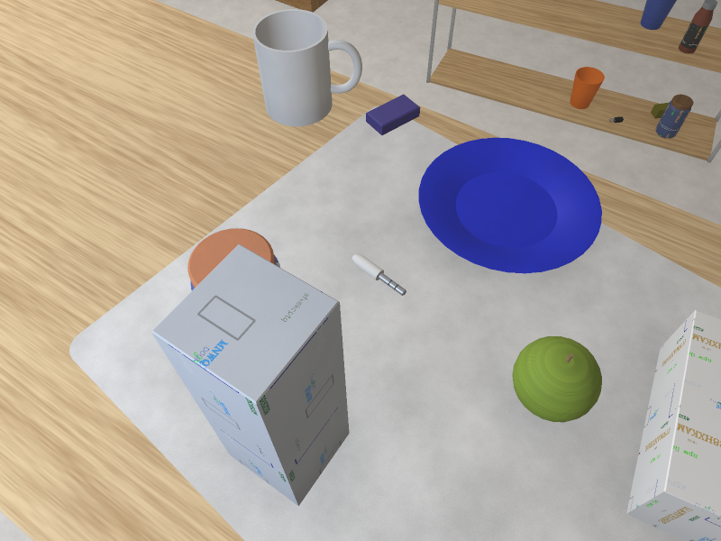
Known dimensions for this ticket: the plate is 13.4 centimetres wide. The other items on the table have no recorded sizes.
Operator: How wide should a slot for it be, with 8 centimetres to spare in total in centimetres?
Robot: 21.4
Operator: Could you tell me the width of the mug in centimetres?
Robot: 8.3
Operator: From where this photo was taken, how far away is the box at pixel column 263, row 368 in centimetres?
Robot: 19.9
